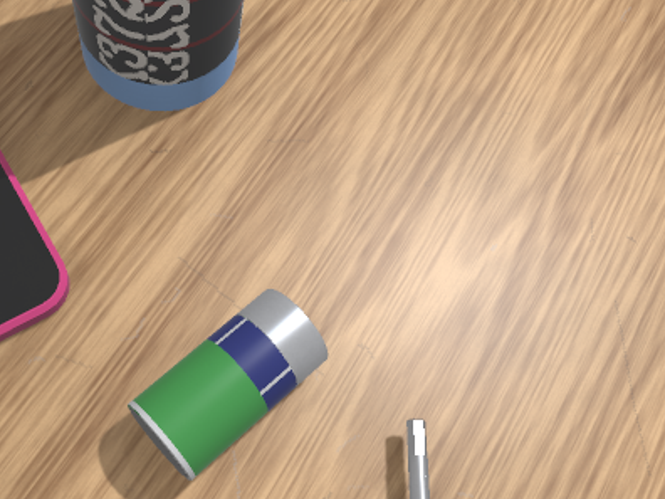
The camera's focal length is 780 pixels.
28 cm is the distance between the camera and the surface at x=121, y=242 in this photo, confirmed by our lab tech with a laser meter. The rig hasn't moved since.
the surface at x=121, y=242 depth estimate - 28 cm
